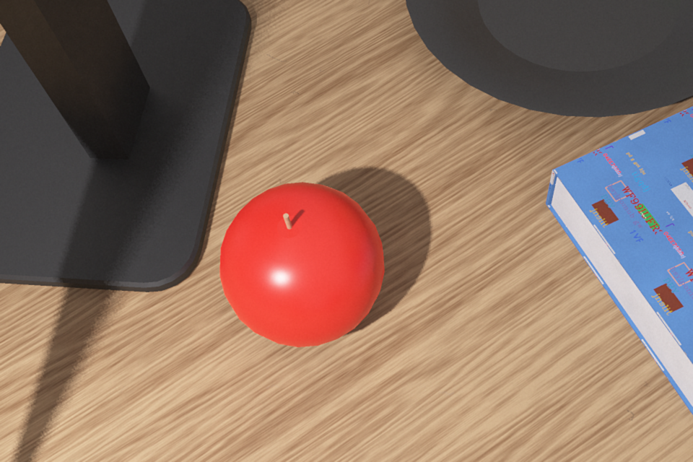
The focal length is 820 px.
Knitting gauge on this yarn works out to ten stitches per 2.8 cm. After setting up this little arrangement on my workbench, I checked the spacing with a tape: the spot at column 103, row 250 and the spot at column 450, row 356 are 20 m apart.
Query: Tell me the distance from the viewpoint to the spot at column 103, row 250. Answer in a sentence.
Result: That's 46.2 cm.
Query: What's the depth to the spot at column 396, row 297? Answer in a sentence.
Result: That's 44 cm.
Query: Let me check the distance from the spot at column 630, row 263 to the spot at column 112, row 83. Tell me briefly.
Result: Just about 29.6 cm.
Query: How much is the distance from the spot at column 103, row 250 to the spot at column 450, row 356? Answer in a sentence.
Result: That 20 m doesn't fit this picture. I'd estimate 20.3 cm.
